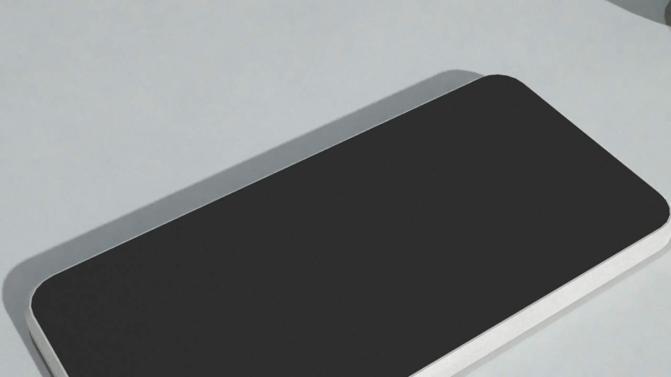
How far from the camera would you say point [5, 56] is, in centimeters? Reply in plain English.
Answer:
It's about 30.4cm away.
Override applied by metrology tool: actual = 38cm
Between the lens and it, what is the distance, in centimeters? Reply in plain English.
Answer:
38cm from the camera.
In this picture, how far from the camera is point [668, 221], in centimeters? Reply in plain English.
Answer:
30.8cm from the camera.
